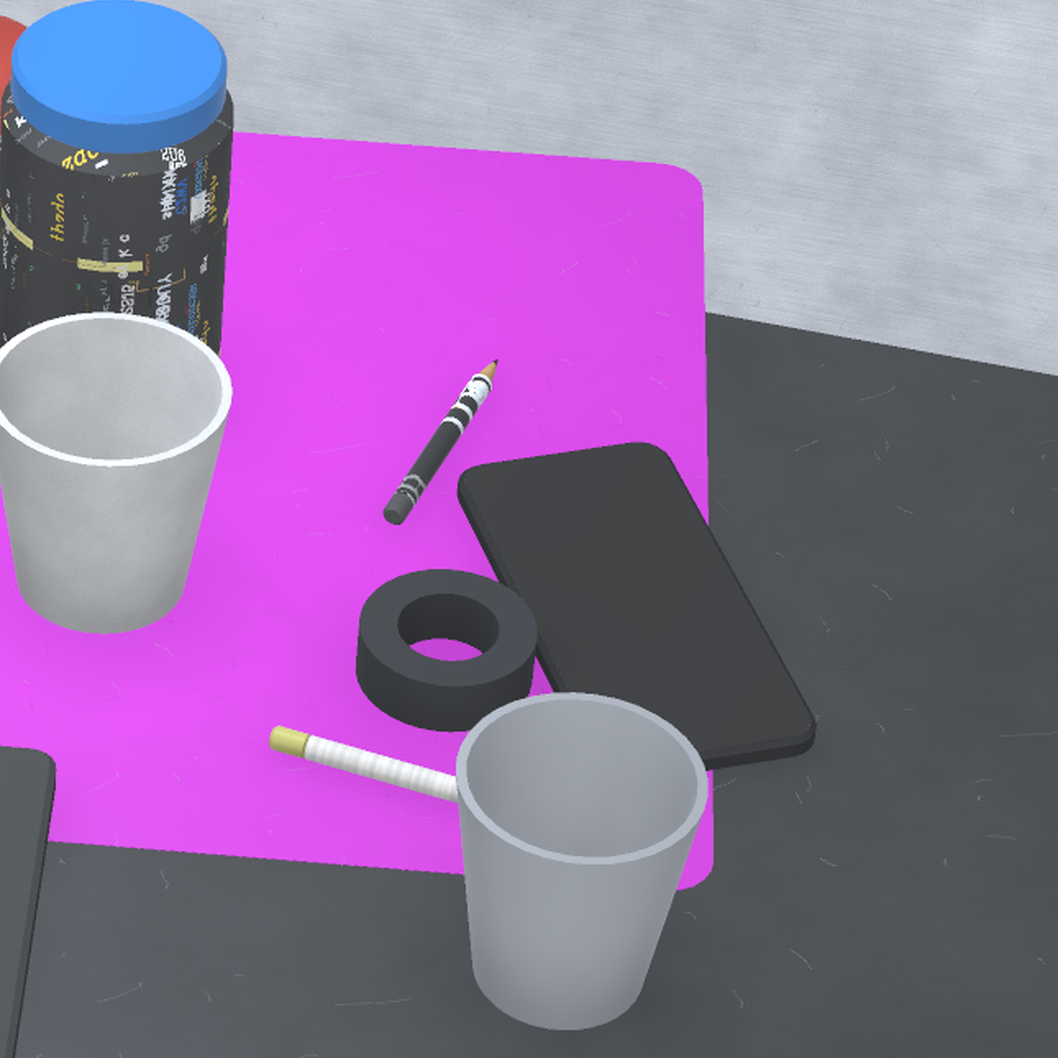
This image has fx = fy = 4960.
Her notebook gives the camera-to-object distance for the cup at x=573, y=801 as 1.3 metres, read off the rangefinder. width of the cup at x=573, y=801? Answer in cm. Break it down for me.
Distance ≈ 130.0 cm, as given
Opposite edges: (460, 823), (674, 895)
Span in pixels = √((674 - 460)² + (895 - 823)²) = 226 px
Real span = distance × span in pixels / focal length = 130.0 × 226 / 4960 = 5.9 cm
